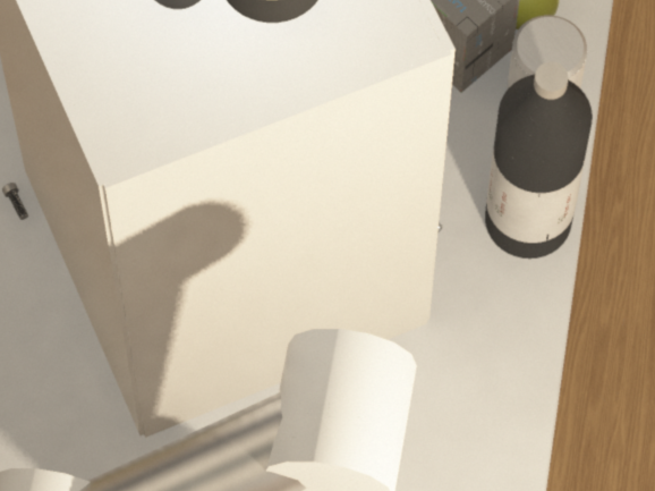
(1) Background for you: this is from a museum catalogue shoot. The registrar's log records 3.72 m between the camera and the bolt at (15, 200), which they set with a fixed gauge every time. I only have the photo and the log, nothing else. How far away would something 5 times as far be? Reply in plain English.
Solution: That would be 18.6 m.
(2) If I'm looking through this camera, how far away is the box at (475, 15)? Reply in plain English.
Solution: The box at (475, 15) has a depth from the camera of 3.67 m.
